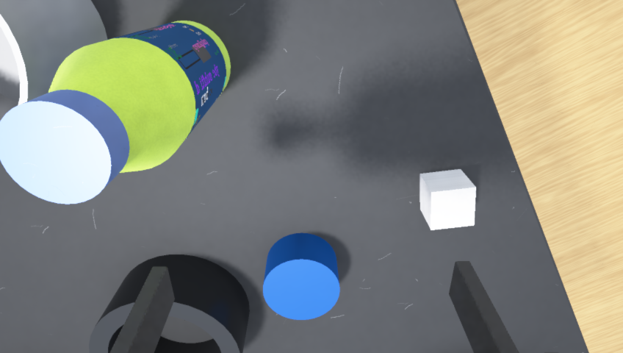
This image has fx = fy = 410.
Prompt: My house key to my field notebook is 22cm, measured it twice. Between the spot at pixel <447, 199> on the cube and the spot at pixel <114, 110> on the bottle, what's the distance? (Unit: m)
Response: About 0.194 metres

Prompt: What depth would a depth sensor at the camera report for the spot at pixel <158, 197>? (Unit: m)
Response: About 0.276 metres

